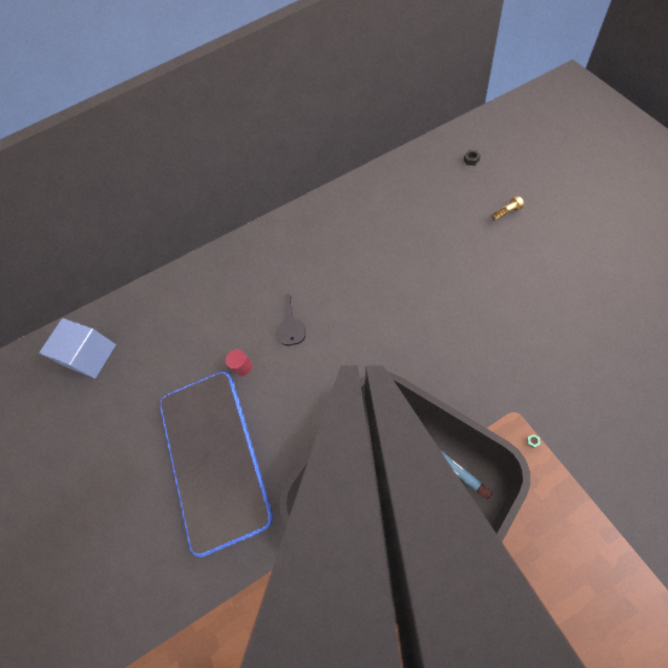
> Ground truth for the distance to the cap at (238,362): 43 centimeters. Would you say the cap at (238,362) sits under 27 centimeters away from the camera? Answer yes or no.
No
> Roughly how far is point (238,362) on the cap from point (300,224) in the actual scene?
I get 18.7 centimeters.
